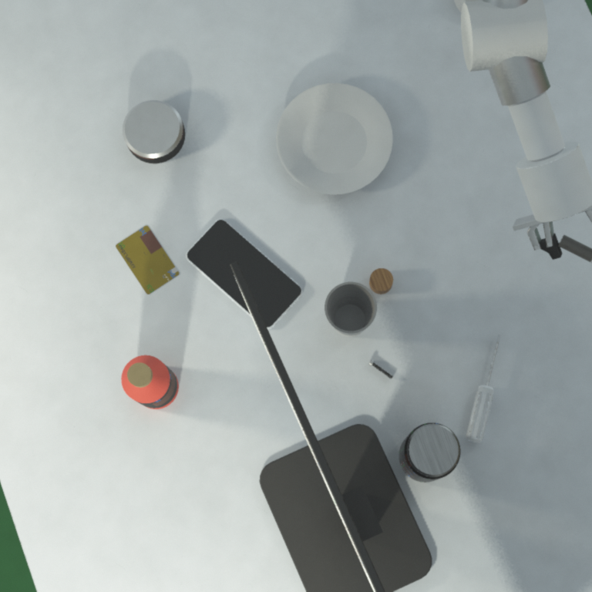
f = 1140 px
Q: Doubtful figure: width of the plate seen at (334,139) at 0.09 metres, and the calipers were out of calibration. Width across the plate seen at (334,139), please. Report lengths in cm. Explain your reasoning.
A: Depth ~ 160.4 cm
Opposite edges: (276, 138), (392, 138)
Size in the image = 392 - 276 = 116 px
Actual size = depth * size in the image / focal length = 160.4 * 116 / 1140 = 16.3 cm
